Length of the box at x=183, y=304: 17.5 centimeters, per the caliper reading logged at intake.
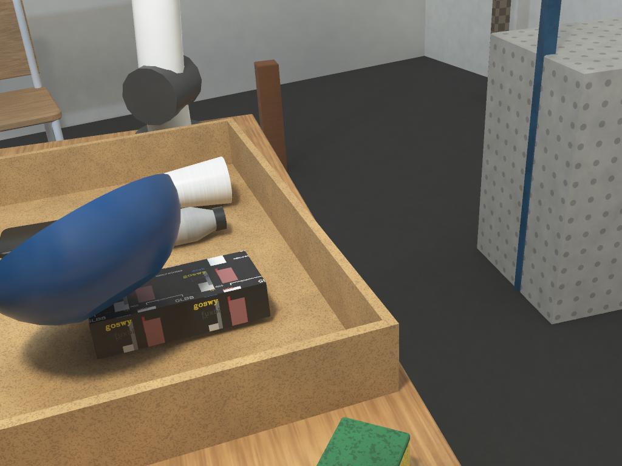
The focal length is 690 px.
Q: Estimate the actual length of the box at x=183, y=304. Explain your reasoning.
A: True size ≈ 17.5 cm (given)
Answer: 17.5 cm
